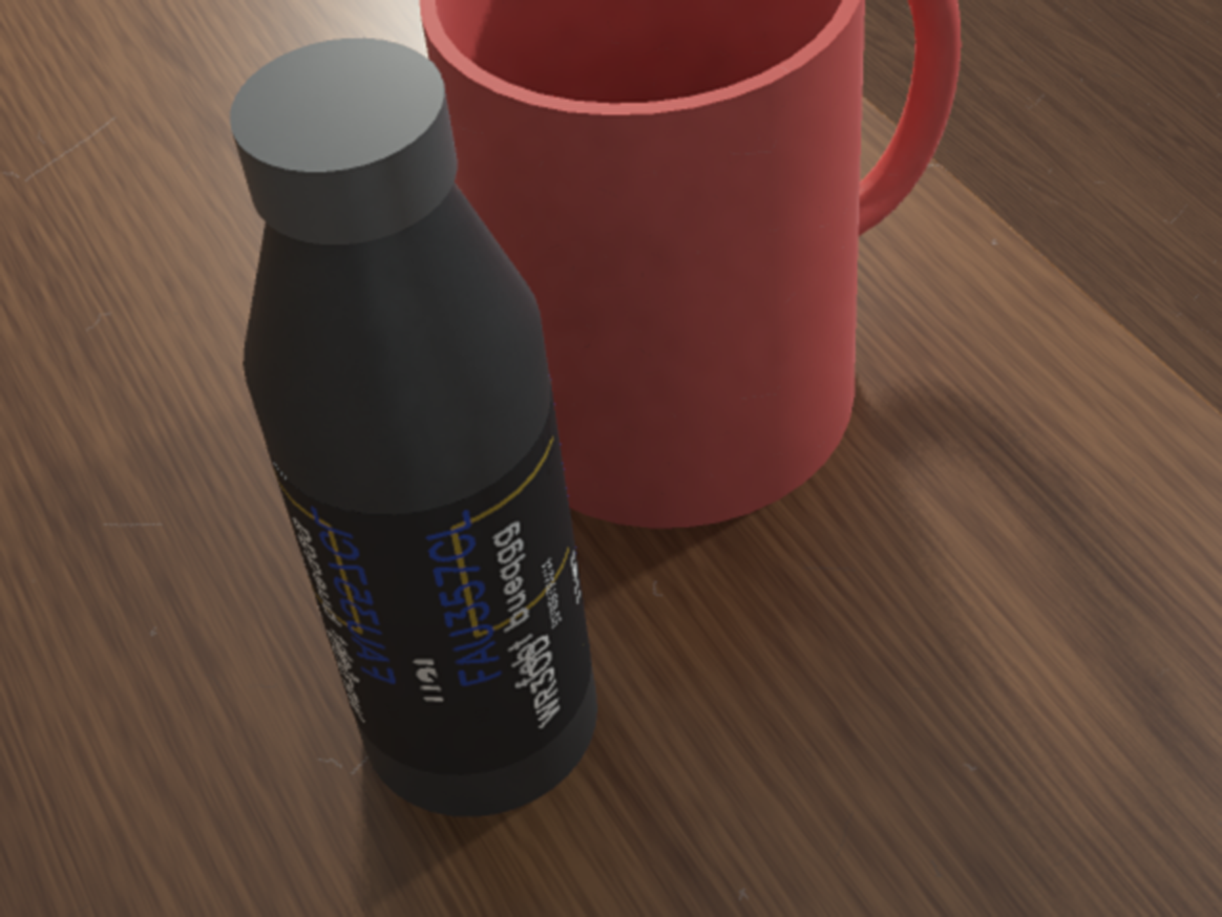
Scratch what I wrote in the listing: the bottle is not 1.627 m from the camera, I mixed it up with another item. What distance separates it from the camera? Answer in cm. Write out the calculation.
Actual span ~ 4.6 cm
Edge pixels: (273, 470), (550, 383)
Apparent span = sqrt((550 - 273)**2 + (470 - 383)**2) = 290 px
Focal length ~ 1850 px
Depth = focal length * actual span / apparent span = 1850 * 4.6 / 290 = 29.3 cm
